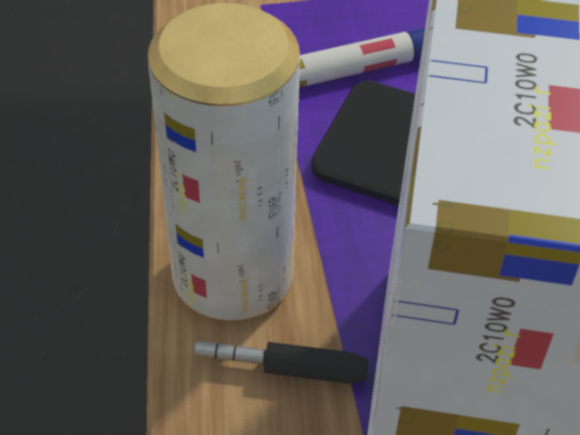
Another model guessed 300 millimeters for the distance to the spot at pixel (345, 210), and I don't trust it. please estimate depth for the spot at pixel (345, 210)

487 millimeters.

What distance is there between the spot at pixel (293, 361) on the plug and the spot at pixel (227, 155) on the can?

100 millimeters.

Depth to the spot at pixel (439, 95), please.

230 millimeters.

